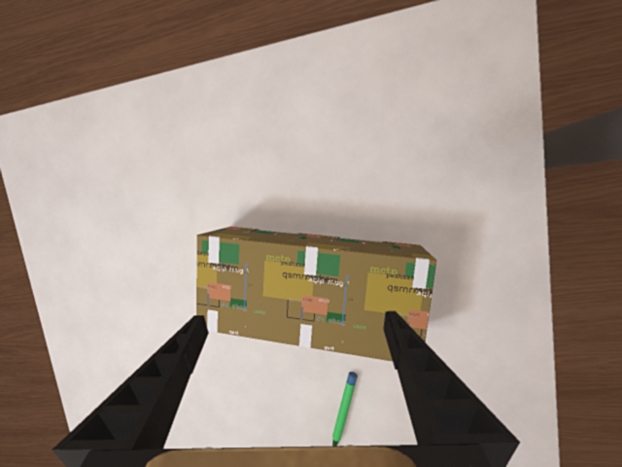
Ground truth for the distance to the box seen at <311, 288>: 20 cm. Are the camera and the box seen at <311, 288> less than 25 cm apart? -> yes
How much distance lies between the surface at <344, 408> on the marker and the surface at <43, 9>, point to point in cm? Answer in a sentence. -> From the surface at <344, 408> on the marker to the surface at <43, 9> it is 118.1 cm.
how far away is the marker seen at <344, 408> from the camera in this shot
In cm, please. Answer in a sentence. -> The distance from the camera to the marker seen at <344, 408> is 26 cm.
